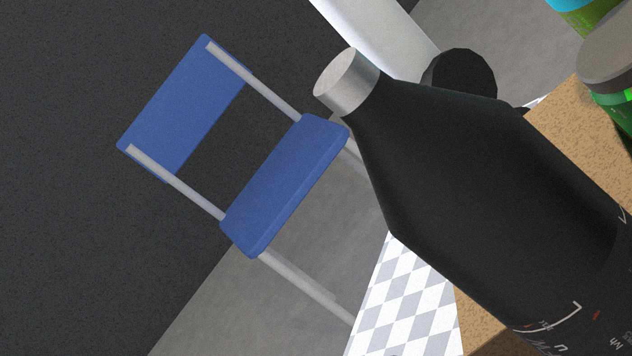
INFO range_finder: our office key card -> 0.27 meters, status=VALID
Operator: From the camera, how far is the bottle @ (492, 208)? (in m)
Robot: approximately 0.44 meters
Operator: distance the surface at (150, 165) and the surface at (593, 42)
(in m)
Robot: approximately 2.258 meters
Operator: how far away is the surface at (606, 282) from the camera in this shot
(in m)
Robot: approximately 0.465 meters
